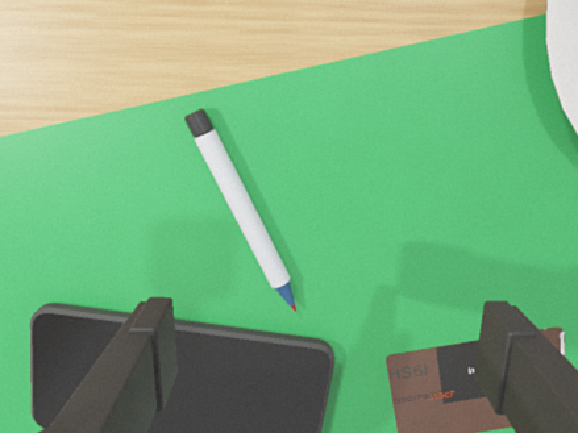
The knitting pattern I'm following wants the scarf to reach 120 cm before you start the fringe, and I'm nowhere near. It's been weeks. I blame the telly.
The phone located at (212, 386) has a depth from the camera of 24.5 cm.
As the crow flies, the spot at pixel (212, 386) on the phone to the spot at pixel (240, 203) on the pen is 9.3 cm.
